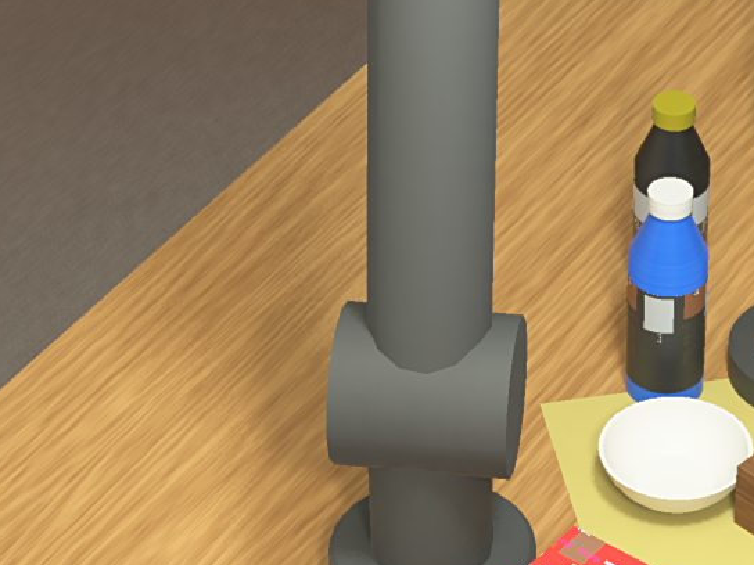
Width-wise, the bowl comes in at 0.1m.
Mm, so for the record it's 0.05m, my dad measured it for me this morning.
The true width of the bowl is 0.05m.
